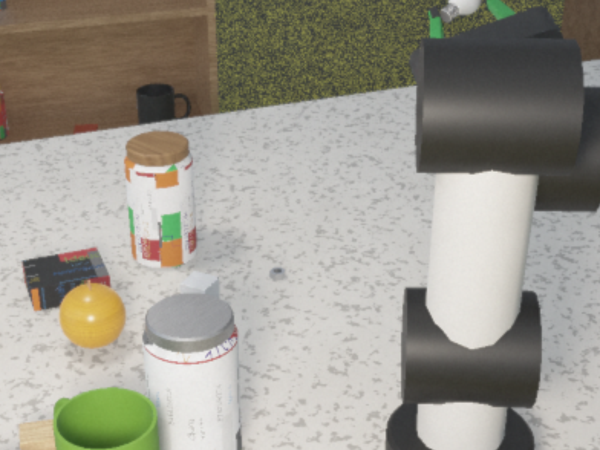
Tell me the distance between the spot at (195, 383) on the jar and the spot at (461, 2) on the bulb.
458 millimetres.
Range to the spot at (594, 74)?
1858 millimetres.
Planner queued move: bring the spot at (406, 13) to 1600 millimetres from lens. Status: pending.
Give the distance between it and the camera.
4402 millimetres.
